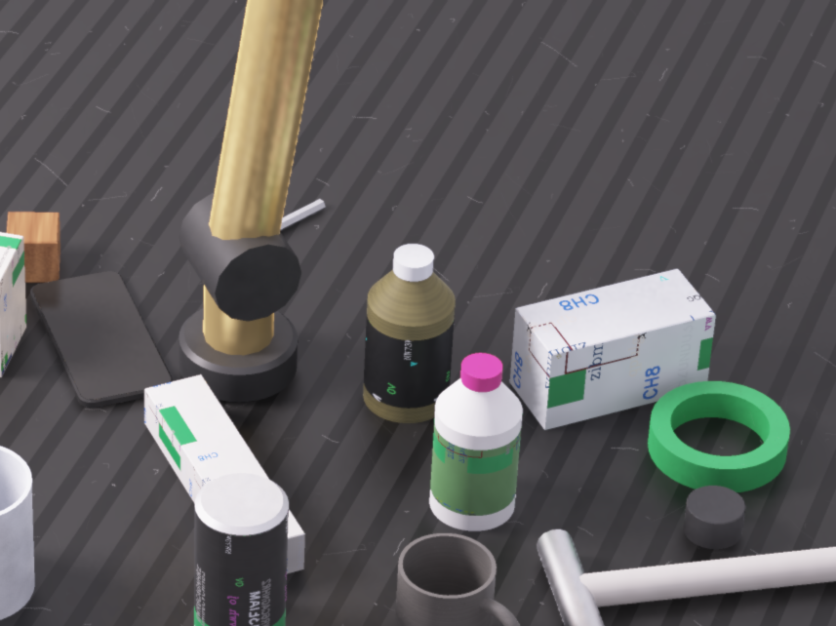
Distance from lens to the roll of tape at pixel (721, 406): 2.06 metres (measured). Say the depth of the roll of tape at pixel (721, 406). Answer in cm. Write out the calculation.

Distance from the camera ≈ 206.0 cm, as given
So the depth is 206.0 cm.
